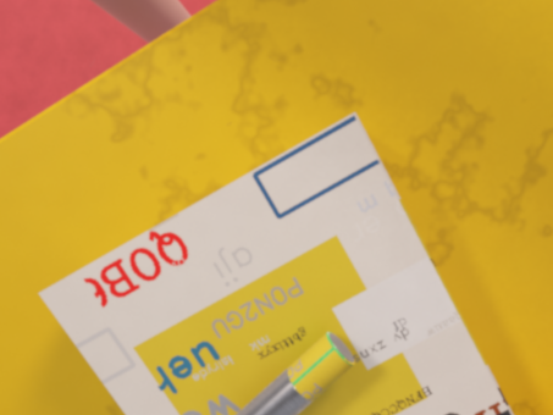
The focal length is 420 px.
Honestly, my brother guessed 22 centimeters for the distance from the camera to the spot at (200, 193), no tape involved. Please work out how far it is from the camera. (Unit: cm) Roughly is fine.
The spot at (200, 193) sits 18 centimeters from the camera.
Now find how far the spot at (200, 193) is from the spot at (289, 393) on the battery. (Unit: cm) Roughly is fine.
Measured in 3D, the distance from the spot at (289, 393) on the battery to the spot at (200, 193) is 9 centimeters.
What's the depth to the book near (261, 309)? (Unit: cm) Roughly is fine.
The book near (261, 309) has a depth from the camera of 15 centimeters.
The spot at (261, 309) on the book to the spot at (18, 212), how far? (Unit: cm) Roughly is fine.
A straight line from the spot at (261, 309) on the book to the spot at (18, 212) would be 11 centimeters long.
